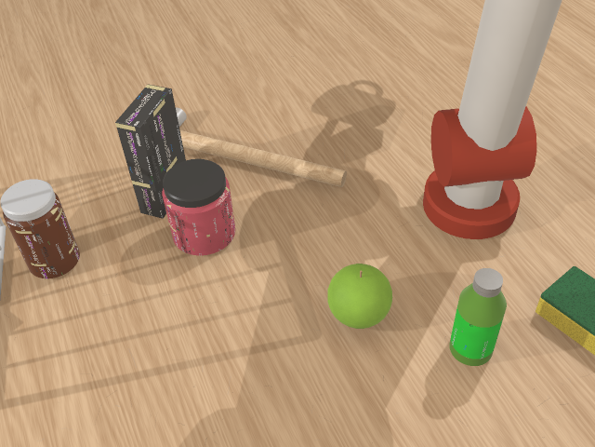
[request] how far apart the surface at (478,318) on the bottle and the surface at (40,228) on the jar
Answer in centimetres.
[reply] roughly 53.4 cm
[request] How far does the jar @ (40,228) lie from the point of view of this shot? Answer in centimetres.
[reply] roughly 86.1 cm
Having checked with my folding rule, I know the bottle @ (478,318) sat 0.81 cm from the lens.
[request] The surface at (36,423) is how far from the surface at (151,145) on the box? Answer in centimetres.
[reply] roughly 36.8 cm
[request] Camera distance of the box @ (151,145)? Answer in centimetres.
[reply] roughly 91.9 cm
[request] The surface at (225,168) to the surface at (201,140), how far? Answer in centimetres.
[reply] roughly 6 cm
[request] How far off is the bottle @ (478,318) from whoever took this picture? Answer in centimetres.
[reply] That 0.81 cm doesn't fit this picture. I'd estimate 75.2 cm.
